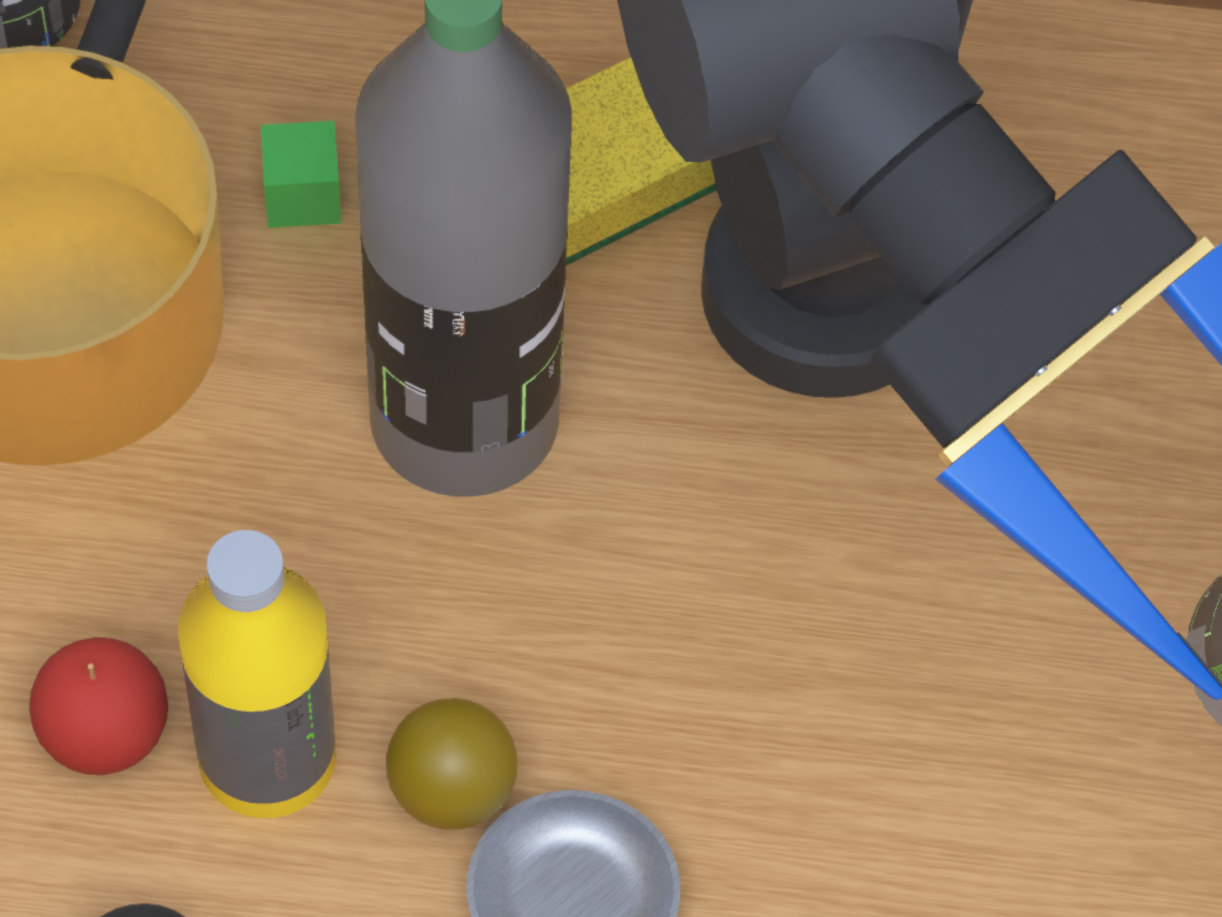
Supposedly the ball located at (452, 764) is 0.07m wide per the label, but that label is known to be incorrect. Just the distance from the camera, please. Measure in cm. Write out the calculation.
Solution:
Real size: about 5.5 cm
Opposite edges: (386, 764), (516, 764)
Size in pixels = 516 - 386 = 130 px
Focal length: about 3500 px
Depth = focal length * real size / size in pixels = 3500 * 5.5 / 130 = 148.1 cm
